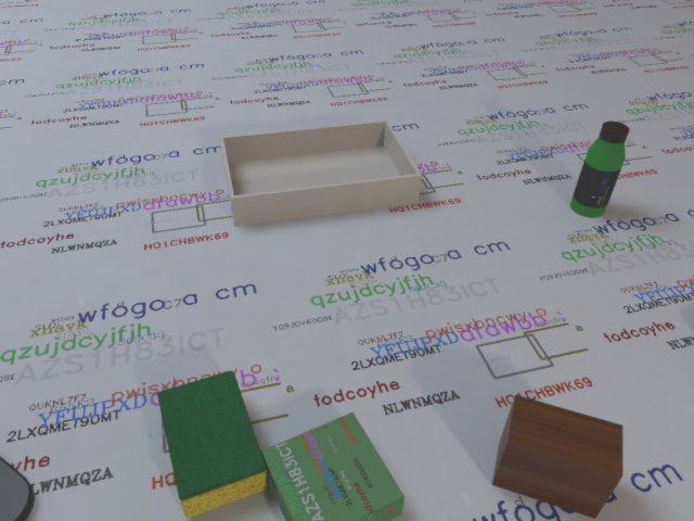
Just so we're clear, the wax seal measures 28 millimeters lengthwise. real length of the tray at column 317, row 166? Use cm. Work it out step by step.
Depth ~ 77.0 cm
Endpoints: (226, 181), (410, 157)
Span in the image = sqrt((410 - 226)**2 + (181 - 157)**2) = 186 px
Focal length ~ 590 px
Physical span = depth * span in the image / focal length = 77.0 * 186 / 590 = 24.3 cm
